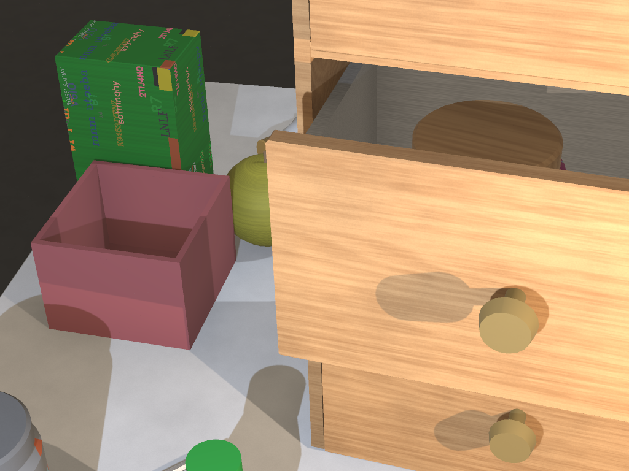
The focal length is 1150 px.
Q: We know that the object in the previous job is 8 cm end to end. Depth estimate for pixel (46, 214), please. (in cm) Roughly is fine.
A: 265 cm
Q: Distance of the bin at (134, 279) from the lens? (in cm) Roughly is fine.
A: 83 cm
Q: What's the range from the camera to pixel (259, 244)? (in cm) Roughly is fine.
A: 94 cm
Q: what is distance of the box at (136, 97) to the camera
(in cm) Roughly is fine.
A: 89 cm
